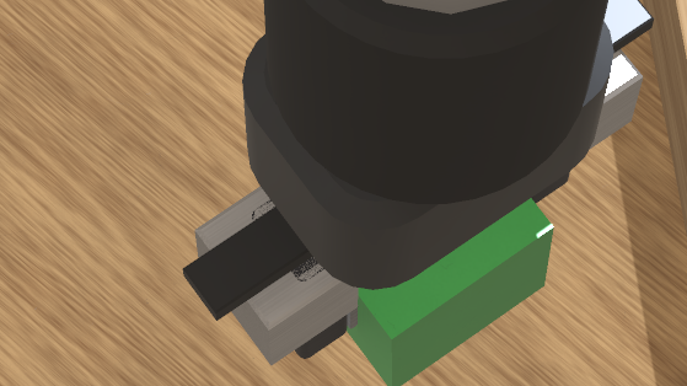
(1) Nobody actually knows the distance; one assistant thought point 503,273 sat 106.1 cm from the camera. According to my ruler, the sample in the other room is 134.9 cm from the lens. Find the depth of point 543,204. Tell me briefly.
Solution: Roughly 176.2 cm from the viewpoint.
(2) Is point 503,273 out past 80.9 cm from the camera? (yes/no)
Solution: no
